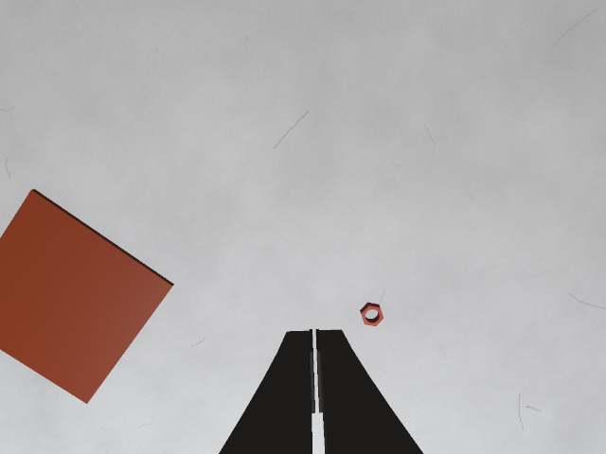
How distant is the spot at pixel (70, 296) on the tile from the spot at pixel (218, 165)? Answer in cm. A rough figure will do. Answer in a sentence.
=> The direct distance between the spot at pixel (70, 296) on the tile and the spot at pixel (218, 165) works out to 9 cm.
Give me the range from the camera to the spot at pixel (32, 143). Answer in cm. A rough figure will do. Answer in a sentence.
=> Along the camera's viewing axis, the spot at pixel (32, 143) is 23 cm out.
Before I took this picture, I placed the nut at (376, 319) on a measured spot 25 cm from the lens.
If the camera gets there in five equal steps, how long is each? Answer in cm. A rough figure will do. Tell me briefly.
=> That would be 5 cm.
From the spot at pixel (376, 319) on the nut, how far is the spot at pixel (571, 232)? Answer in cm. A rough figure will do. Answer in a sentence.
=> Taking depth into account, the spot at pixel (376, 319) on the nut and the spot at pixel (571, 232) are 10 cm apart.
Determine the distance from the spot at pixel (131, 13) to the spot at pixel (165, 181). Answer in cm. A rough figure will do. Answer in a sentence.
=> The Euclidean distance from the spot at pixel (131, 13) to the spot at pixel (165, 181) measures 7 cm.
